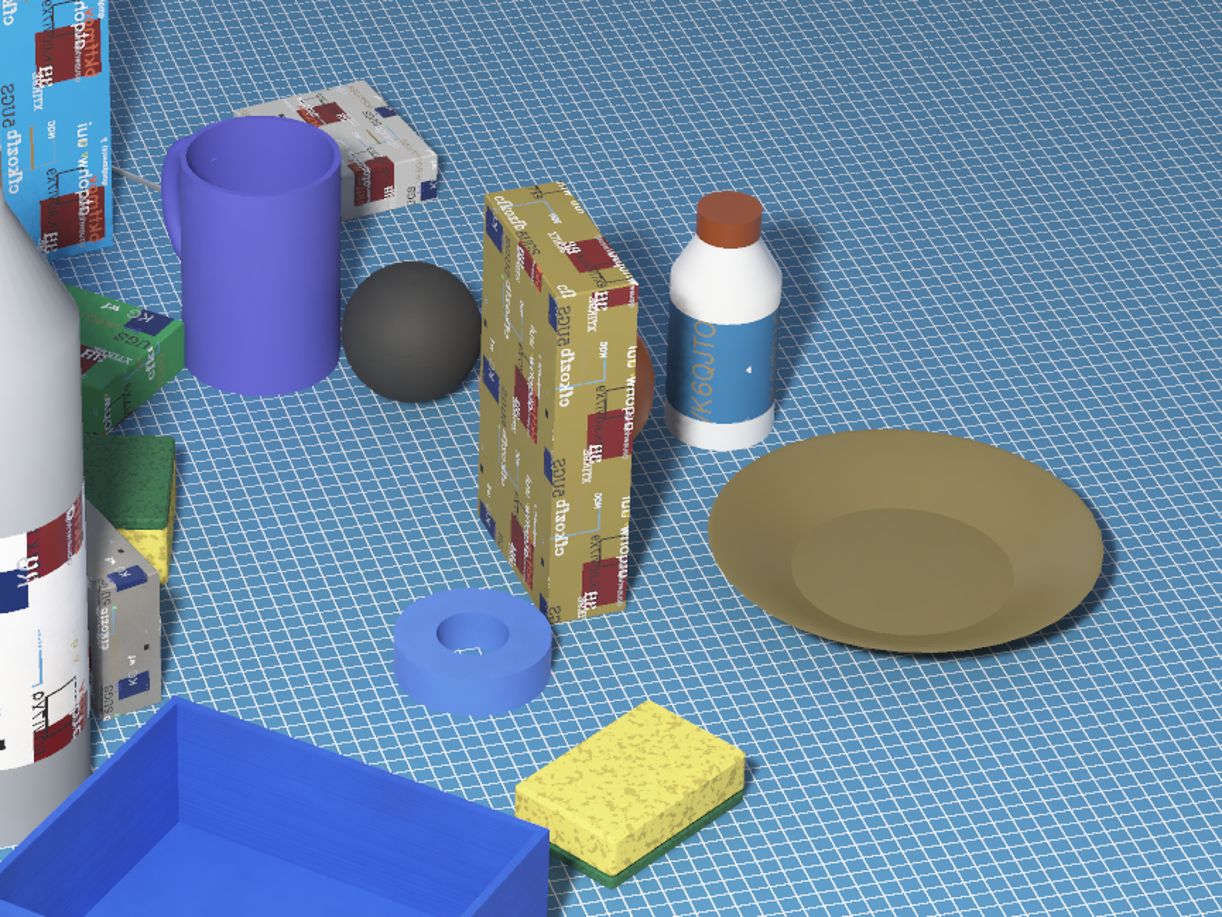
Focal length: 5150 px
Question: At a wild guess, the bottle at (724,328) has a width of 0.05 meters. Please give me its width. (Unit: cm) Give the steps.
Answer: Distance from the camera ~ 237.8 cm
Opposite edges: (668, 317), (778, 323)
Apparent span = sqrt((778 - 668)**2 + (323 - 317)**2) = 110 px
Physical span = distance from the camera * apparent span / focal length = 237.8 * 110 / 5150 = 5.1 cm
